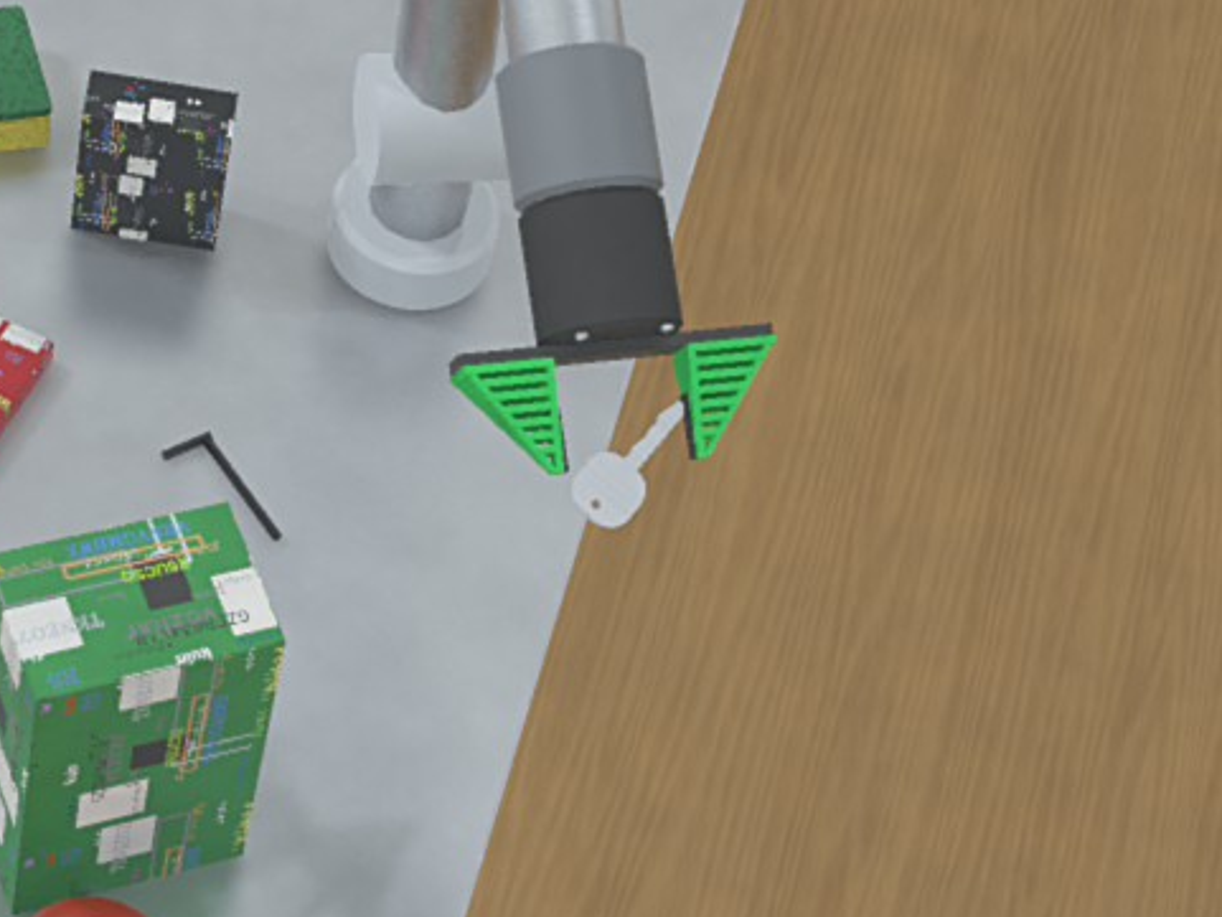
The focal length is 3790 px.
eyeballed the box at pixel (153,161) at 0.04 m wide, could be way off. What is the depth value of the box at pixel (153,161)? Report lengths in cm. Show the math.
Actual size ≈ 6.8 cm
Edges: (79, 149), (225, 171)
Apparent size = √((225 - 79)² + (171 - 149)²) = 148 px
Depth = focal length · actual size / apparent size = 3790 · 6.8 / 148 = 174.1 cm
